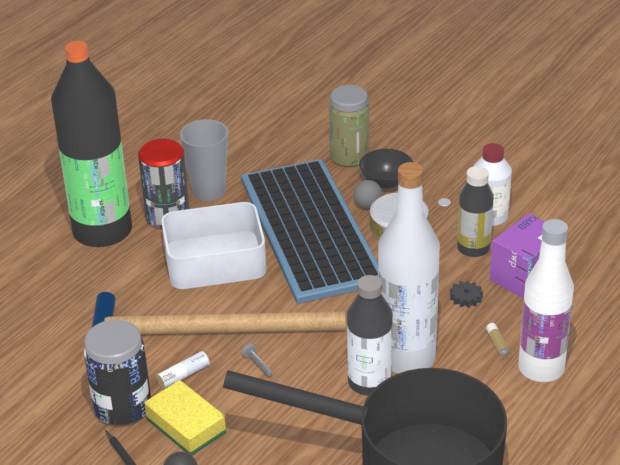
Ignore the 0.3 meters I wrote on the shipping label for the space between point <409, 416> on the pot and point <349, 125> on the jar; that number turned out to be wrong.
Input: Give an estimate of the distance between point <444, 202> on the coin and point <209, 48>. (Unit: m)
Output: ~0.59 meters
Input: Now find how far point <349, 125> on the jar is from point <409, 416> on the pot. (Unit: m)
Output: ~0.56 meters
